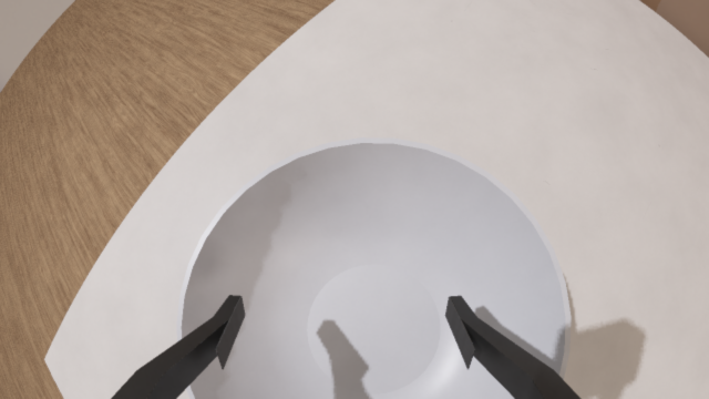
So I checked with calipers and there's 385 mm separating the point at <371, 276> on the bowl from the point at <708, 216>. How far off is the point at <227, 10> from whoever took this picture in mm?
1889 mm
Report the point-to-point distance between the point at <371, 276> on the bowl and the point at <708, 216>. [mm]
385 mm
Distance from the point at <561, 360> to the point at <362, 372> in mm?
133 mm
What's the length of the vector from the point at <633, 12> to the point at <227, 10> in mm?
2313 mm
